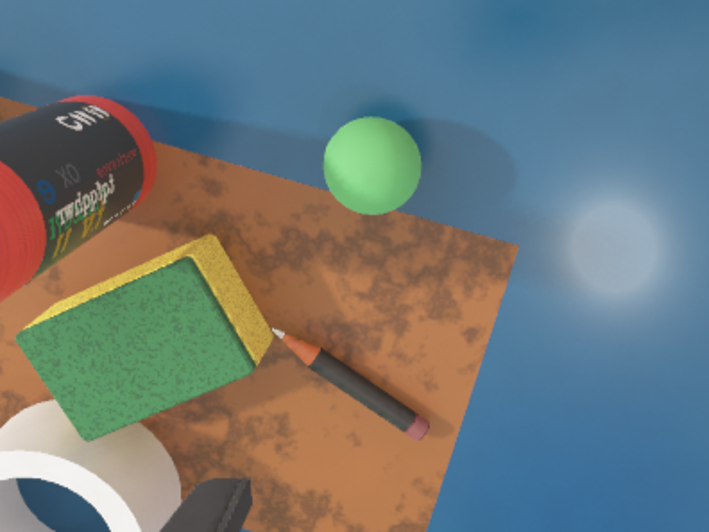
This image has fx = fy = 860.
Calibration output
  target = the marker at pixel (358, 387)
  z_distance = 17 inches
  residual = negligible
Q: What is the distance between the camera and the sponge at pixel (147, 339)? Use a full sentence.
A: The z-distance from the camera to the sponge at pixel (147, 339) is 16.1 inches.
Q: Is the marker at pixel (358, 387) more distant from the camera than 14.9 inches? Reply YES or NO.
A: YES
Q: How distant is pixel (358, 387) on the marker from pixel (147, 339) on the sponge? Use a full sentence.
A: The Euclidean distance from pixel (147, 339) on the sponge to pixel (358, 387) on the marker measures 4 inches.
